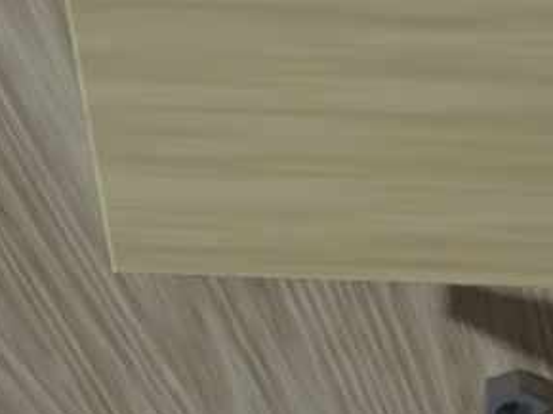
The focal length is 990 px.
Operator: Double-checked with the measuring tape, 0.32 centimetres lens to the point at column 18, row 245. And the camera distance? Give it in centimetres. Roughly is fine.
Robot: 0.32 centimetres can't be right. It looks like about 21 centimetres.
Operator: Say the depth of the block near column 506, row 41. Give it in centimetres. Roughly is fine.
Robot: Close to 11 centimetres.
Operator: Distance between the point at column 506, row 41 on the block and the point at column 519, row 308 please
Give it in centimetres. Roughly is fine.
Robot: Estimated: 11 centimetres.
